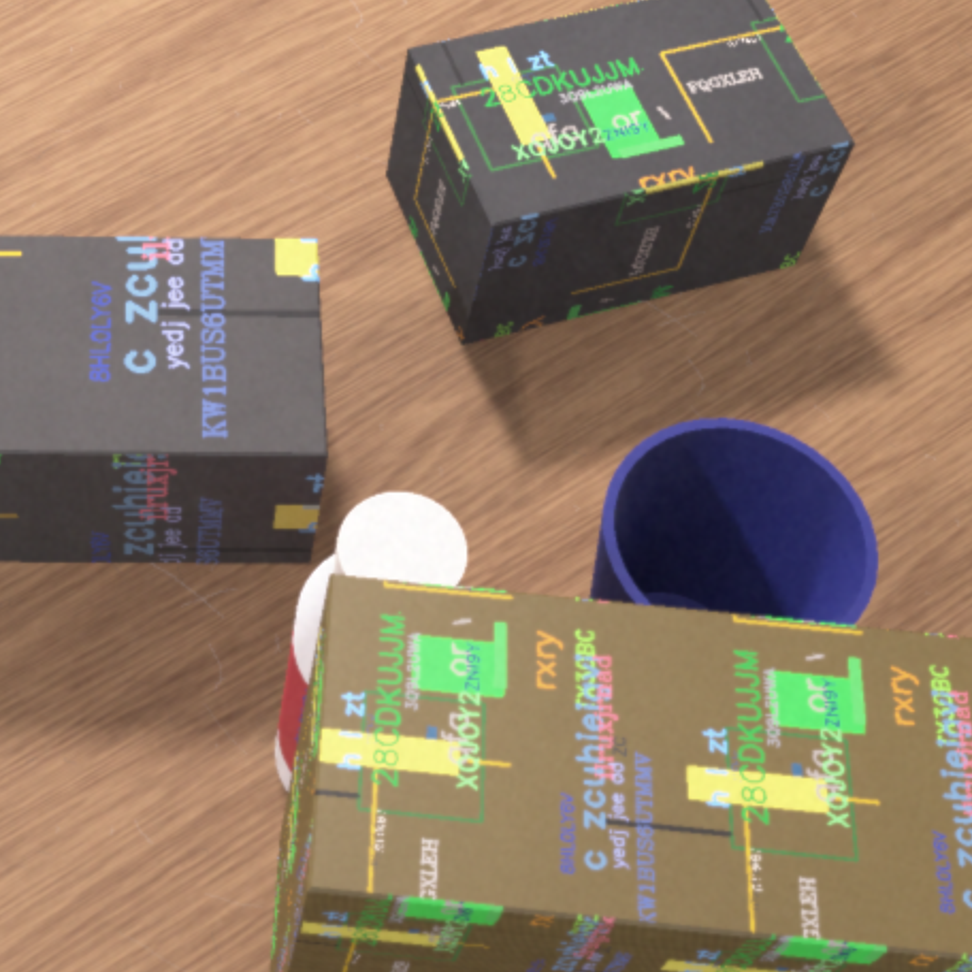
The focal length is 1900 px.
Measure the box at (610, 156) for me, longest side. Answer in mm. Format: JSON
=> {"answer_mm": 140}
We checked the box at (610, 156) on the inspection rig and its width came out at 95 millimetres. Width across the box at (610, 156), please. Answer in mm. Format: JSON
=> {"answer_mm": 95}
